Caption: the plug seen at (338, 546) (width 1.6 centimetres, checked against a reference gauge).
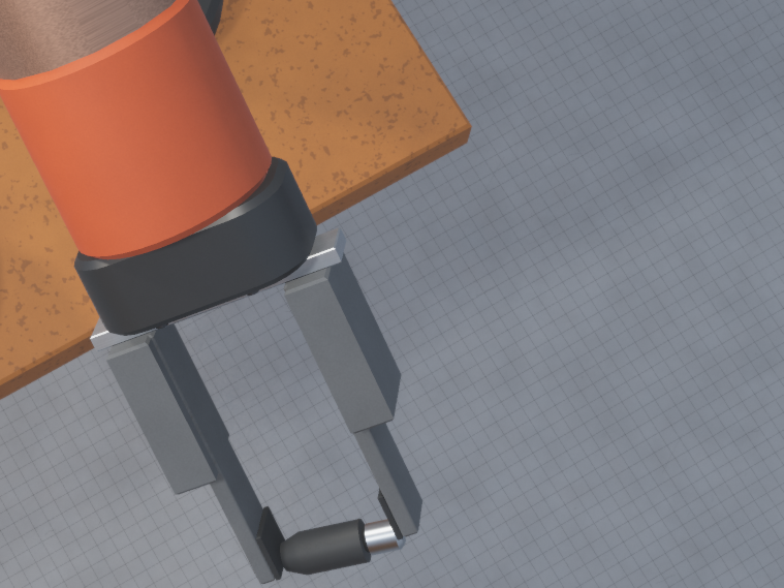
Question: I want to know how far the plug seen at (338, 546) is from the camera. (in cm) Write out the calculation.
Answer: Physical size = 1.6 cm (as stated)
Edge pixels: (338, 523), (347, 566)
Size in the image = √((347 − 338)² + (566 − 523)²) = 44 px
Focal length ≈ 2570 px
Depth = focal length × physical size ÷ size in the image = 2570 × 1.6 ÷ 44 = 93.5 cm
